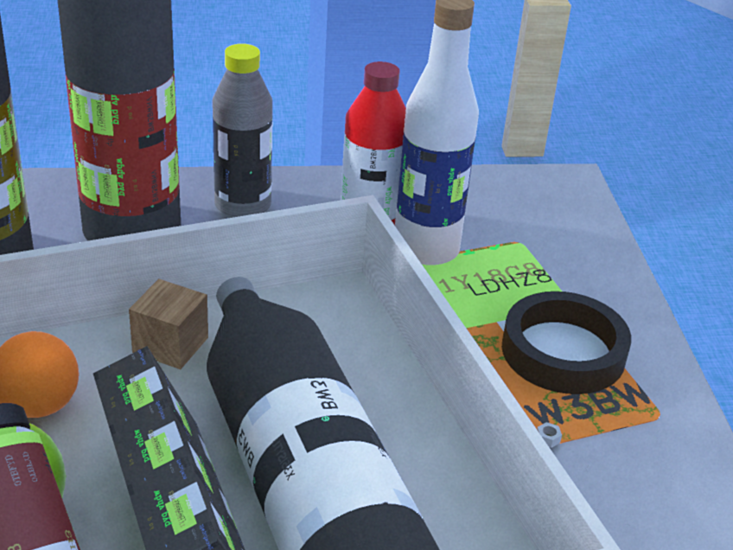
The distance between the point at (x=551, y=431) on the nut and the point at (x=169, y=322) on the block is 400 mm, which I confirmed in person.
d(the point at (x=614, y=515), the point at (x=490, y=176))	593 mm
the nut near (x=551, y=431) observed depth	1157 mm
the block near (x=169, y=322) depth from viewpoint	1167 mm
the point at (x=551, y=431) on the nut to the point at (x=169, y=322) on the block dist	400 mm
